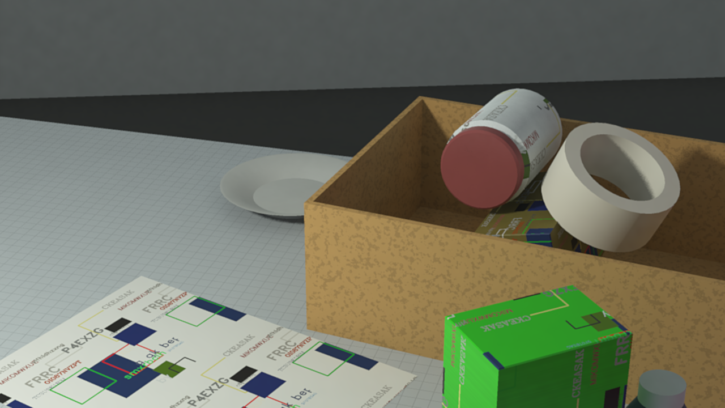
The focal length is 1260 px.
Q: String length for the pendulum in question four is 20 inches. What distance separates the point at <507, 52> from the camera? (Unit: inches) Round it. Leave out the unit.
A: 141
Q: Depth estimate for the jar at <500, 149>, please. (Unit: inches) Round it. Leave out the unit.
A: 41
